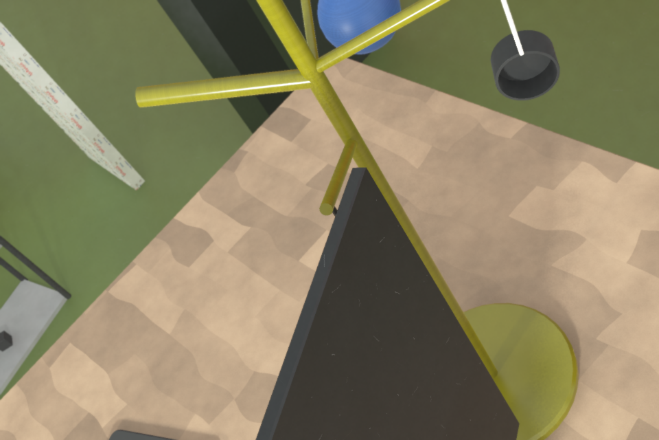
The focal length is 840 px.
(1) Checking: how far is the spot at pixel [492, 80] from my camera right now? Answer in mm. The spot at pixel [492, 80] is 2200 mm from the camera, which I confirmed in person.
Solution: 2200 mm
